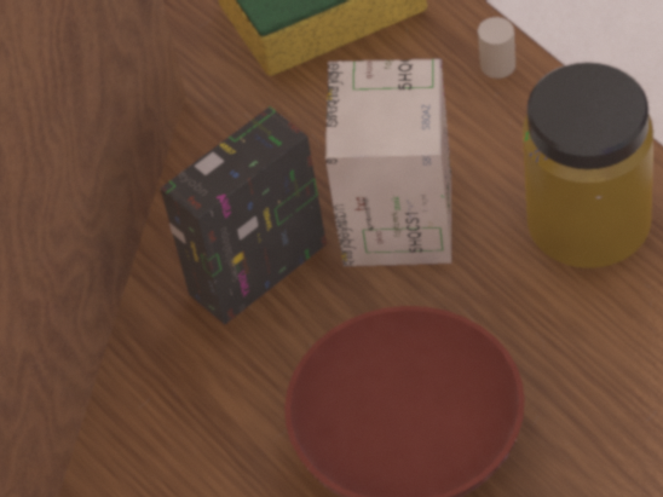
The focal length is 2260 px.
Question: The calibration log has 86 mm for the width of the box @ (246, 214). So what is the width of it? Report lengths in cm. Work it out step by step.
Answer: Real size = 8.6 cm, as given
So the width is 8.6 cm.
